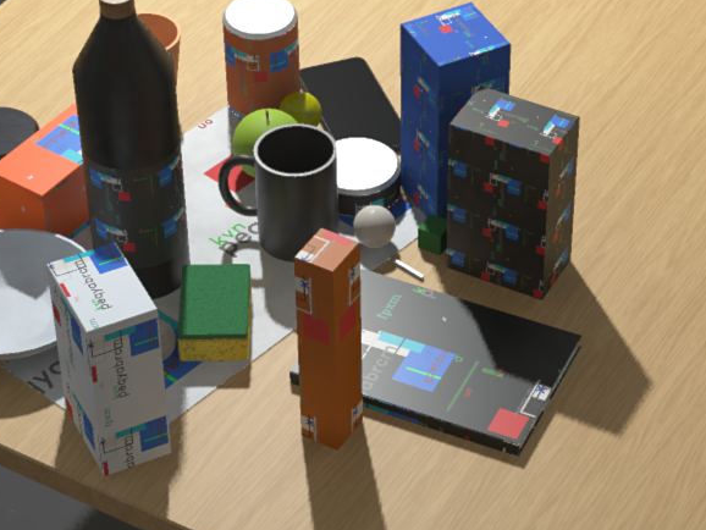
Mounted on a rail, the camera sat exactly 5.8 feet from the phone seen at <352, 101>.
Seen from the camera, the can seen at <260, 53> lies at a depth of 5.6 feet.
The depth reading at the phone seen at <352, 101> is 5.8 feet.
